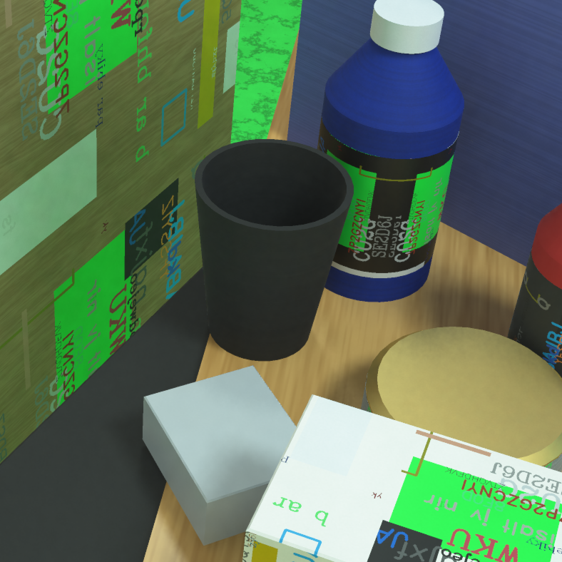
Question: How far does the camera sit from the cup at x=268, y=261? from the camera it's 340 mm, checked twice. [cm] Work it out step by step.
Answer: Distance from the camera = 34.0 cm (given)
So the depth is 34.0 cm.
